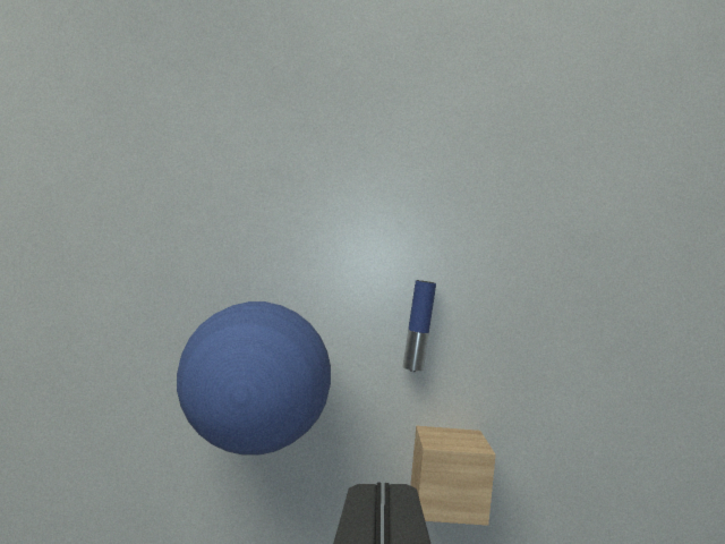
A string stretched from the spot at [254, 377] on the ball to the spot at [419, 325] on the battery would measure 90 mm.
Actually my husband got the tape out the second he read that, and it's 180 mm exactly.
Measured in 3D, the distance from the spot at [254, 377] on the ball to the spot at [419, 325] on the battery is 180 mm.
